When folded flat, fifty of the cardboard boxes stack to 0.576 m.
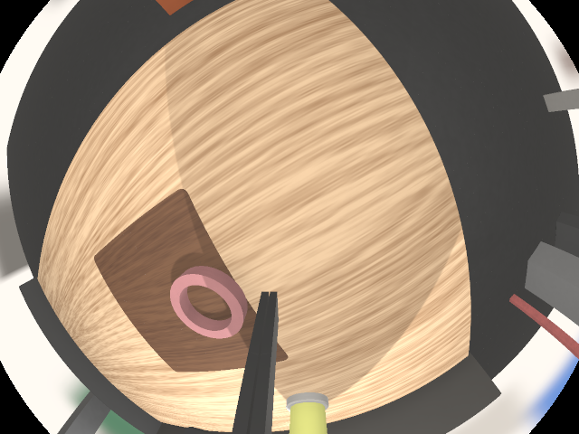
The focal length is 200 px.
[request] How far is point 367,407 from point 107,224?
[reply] The Euclidean distance from point 367,407 to point 107,224 measures 0.683 m.
